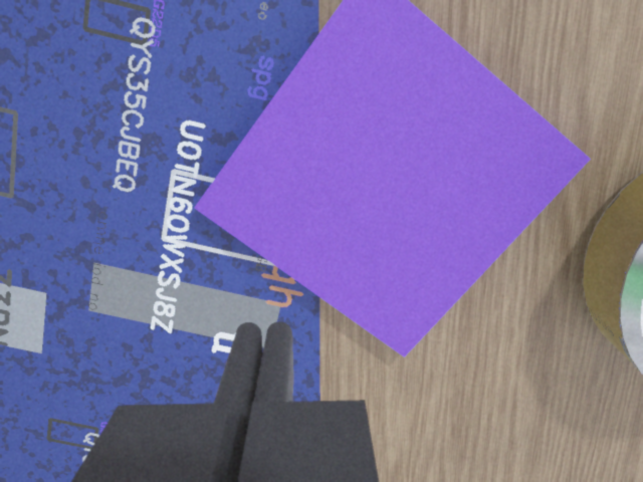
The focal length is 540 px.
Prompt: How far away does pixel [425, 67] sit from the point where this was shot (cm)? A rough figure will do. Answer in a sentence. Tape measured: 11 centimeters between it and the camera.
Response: Measured from the camera, pixel [425, 67] is 11 centimeters away.

